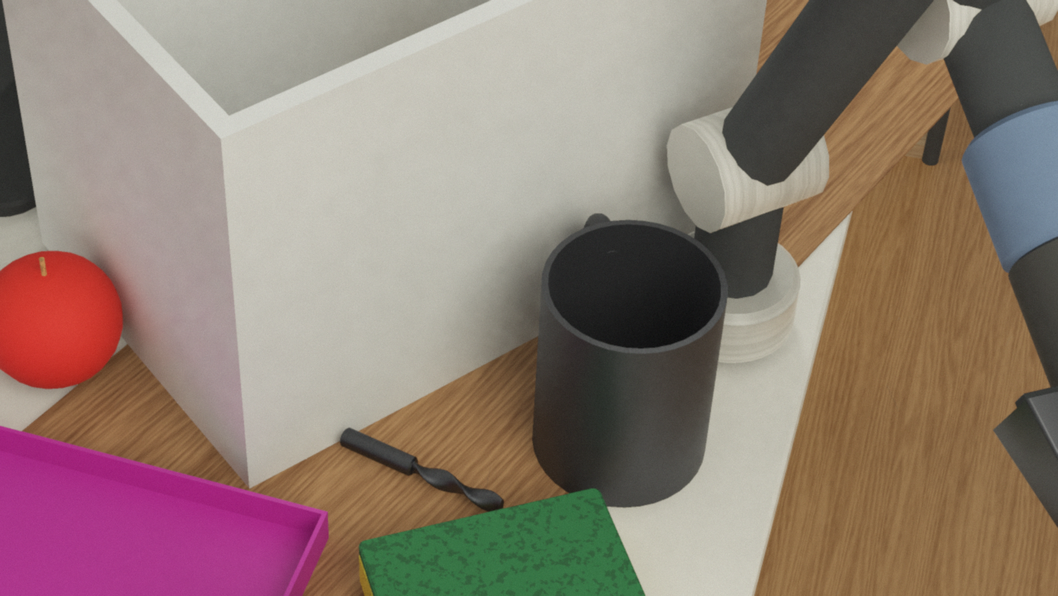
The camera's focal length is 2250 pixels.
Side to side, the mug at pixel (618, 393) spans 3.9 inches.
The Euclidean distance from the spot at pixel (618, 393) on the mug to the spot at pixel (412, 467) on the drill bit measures 5.6 inches.
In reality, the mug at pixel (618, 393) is 3.9 inches wide.
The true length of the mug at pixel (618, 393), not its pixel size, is 6.3 inches.
